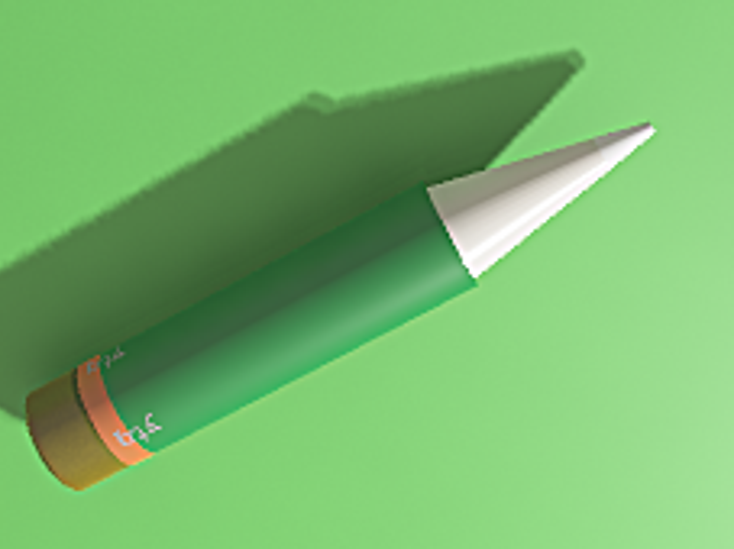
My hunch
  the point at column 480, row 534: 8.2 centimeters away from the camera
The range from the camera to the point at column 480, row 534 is 25.1 centimeters.
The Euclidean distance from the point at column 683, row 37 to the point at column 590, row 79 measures 1.5 centimeters.
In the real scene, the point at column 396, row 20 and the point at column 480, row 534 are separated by 9.3 centimeters, point to point.
